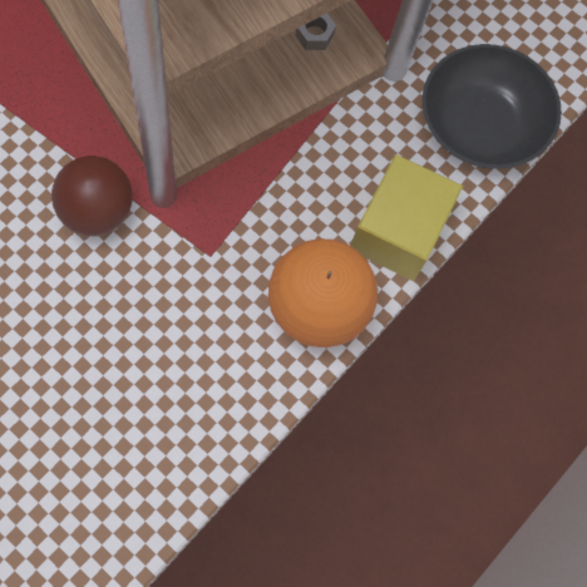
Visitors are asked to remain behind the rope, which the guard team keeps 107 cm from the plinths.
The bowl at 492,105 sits 72 cm from the camera.
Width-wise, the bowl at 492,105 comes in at 10 cm.
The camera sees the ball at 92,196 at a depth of 64 cm.
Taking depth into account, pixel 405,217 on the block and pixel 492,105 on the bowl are 14 cm apart.
